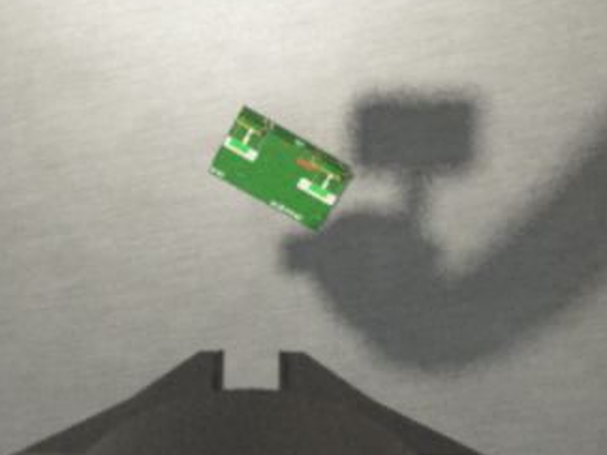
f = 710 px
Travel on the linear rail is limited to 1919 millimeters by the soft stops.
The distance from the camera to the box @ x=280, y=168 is 440 millimeters.
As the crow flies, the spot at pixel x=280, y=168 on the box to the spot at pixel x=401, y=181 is 86 millimeters.
